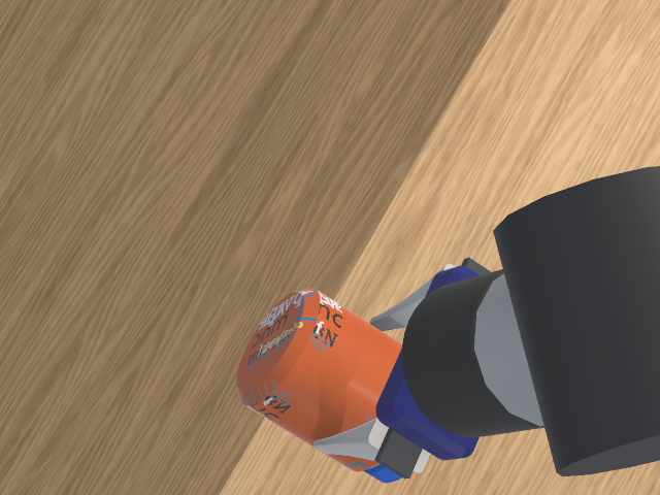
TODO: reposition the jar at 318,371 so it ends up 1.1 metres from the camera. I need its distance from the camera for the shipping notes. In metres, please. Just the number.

1.017

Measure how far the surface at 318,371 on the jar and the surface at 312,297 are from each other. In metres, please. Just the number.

0.042

